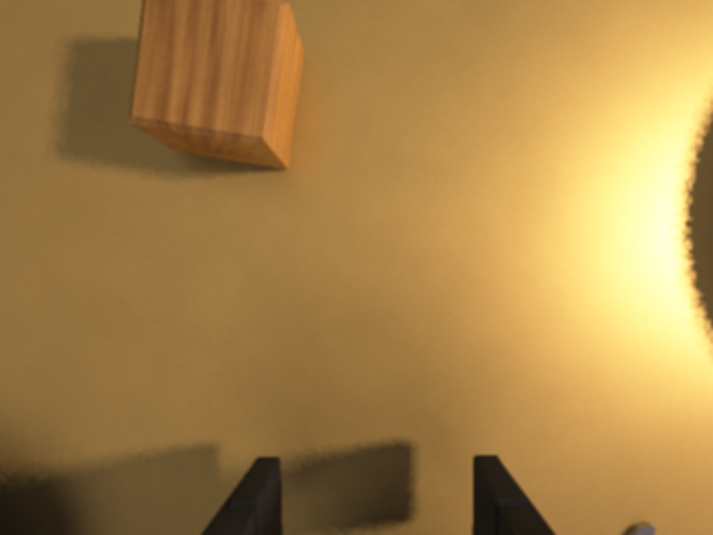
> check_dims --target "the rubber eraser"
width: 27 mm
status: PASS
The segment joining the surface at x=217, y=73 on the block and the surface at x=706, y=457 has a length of 178 mm.
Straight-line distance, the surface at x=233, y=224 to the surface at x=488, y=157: 78 mm.
